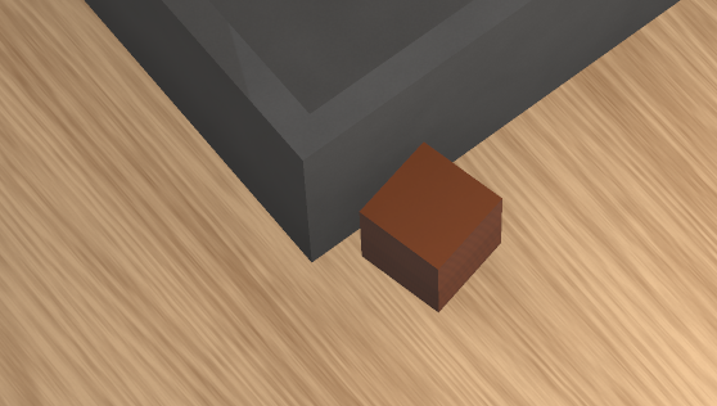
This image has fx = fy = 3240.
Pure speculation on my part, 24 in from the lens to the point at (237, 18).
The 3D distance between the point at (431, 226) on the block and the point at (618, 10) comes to 4 in.
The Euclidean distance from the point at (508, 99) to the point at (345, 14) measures 3 in.
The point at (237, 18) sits 45 in from the camera.
